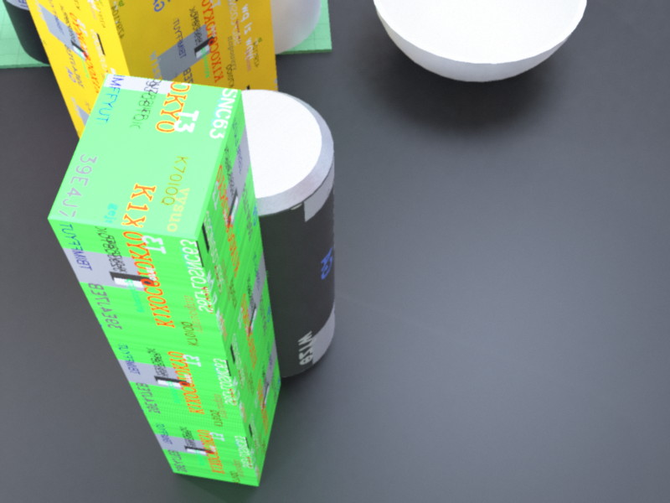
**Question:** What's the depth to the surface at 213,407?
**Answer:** approx. 0.295 meters

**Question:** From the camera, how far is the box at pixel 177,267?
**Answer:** approx. 0.216 meters

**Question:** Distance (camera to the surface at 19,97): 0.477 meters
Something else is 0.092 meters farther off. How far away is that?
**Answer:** 0.569 meters

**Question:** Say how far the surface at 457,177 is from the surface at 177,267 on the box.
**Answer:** approx. 0.256 meters

